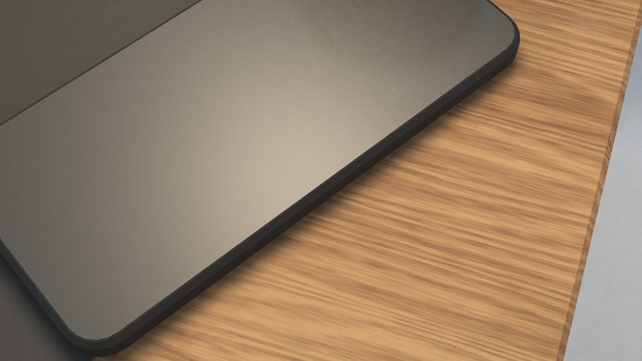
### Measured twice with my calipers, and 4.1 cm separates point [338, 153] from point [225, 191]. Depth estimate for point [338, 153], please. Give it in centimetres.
34.8 cm

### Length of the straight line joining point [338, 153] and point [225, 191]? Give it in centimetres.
4.1 cm

